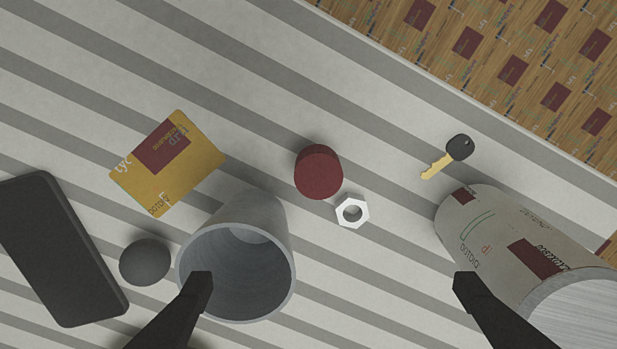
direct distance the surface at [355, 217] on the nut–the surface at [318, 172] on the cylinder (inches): 2.4
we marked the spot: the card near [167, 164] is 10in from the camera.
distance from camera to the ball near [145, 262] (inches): 9.7
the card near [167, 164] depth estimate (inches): 10
